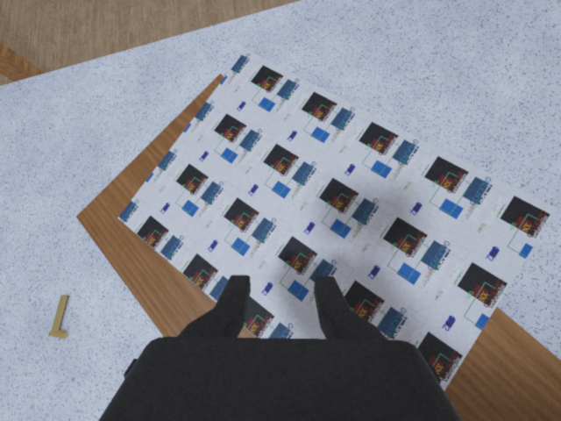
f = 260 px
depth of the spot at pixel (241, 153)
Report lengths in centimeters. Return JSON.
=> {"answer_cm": 23.9}
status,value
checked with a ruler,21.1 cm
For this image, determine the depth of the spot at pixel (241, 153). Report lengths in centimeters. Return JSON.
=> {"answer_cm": 21.1}
